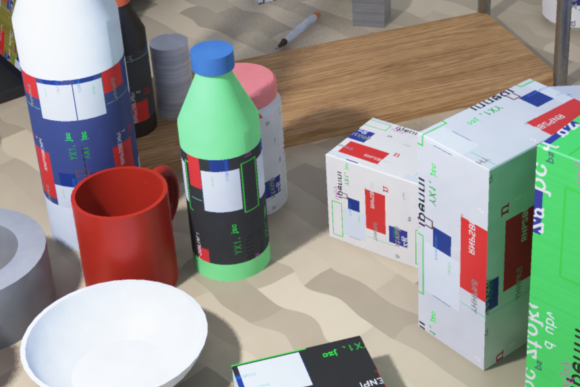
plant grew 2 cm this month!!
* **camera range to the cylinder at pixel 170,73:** 108 cm
